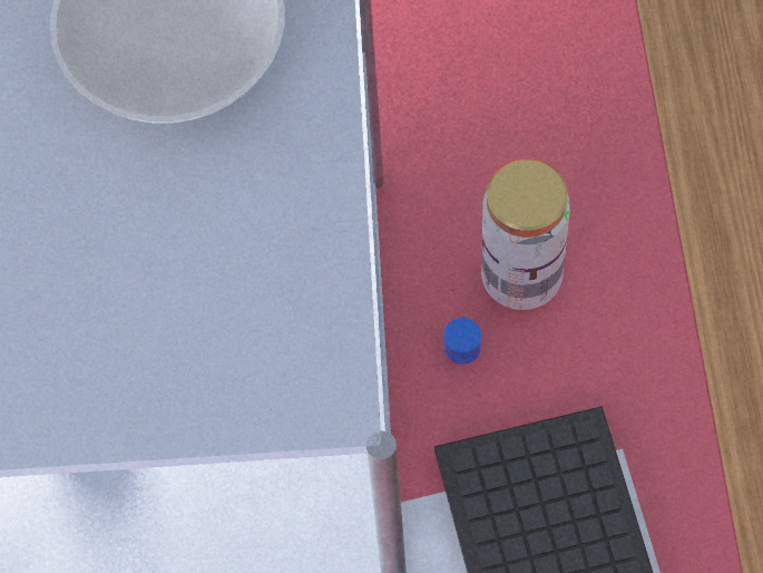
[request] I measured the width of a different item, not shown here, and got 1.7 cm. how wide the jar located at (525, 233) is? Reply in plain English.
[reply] The physical width of the jar located at (525, 233) comes out to 6.2 cm.
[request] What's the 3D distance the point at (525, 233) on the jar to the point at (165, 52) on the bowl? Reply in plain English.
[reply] A straight line from the point at (525, 233) on the jar to the point at (165, 52) on the bowl would be 52.6 cm long.
